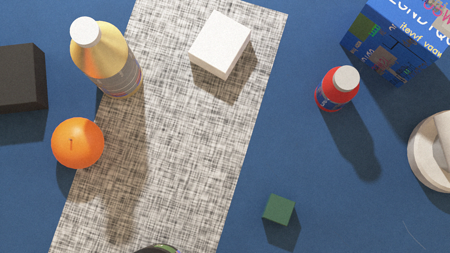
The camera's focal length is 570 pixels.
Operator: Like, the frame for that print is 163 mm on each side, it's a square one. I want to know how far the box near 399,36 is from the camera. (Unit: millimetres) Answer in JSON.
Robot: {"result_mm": 652}
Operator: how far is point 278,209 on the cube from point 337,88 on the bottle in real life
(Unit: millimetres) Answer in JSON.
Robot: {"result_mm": 172}
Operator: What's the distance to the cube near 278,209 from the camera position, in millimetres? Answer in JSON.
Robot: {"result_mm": 725}
